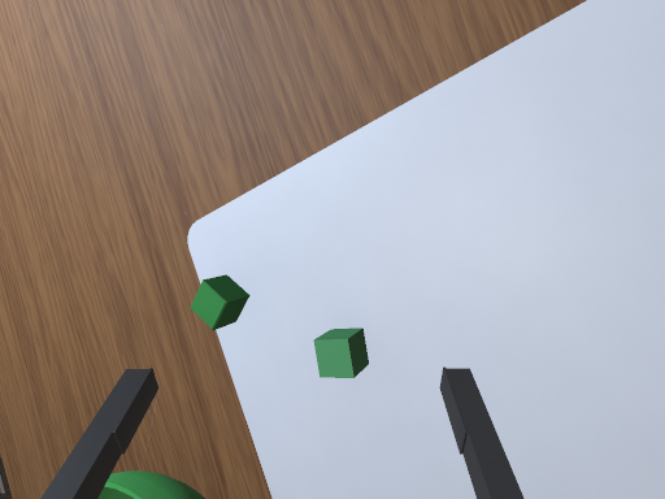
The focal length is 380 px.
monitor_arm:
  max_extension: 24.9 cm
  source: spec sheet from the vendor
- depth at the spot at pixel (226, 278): 20.7 cm
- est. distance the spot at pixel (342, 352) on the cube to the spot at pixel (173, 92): 17.5 cm
